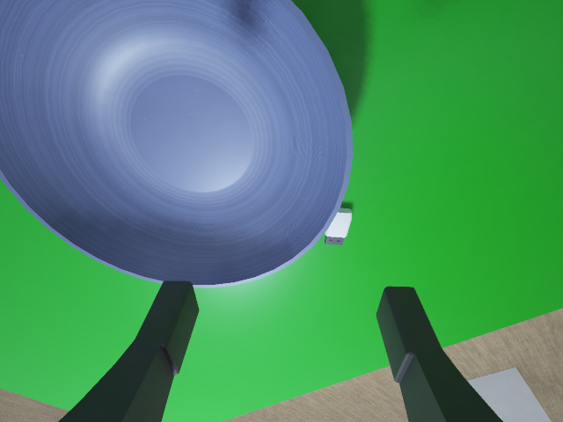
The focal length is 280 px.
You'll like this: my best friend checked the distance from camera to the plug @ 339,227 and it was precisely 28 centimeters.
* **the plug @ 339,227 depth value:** 28 centimeters
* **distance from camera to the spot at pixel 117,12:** 17 centimeters
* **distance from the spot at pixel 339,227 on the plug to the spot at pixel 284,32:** 18 centimeters
